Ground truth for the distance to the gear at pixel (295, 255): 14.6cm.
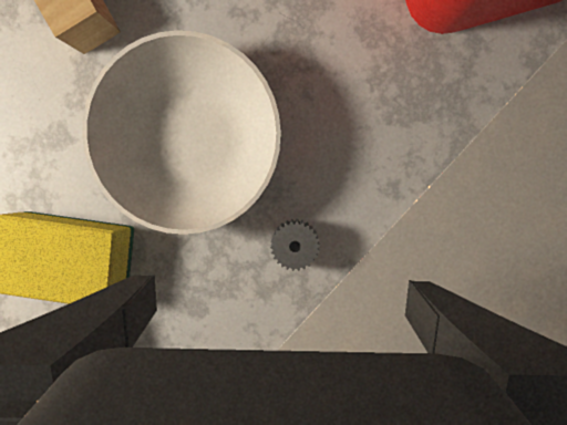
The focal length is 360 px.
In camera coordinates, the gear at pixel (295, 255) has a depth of 14.6cm.
